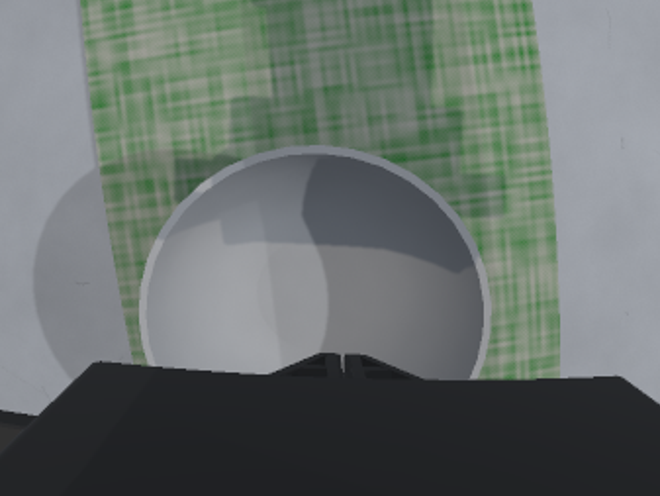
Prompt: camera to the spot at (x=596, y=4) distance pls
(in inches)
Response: ~10.3 inches

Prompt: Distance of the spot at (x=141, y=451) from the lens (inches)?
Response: ~2.5 inches

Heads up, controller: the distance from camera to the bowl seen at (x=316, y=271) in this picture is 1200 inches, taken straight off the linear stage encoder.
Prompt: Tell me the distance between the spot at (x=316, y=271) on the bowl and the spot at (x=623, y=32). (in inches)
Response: ~7.1 inches

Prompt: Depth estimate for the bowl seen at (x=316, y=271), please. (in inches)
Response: It looks closer to 11 inches, so I'd double-check that 1200 inches.

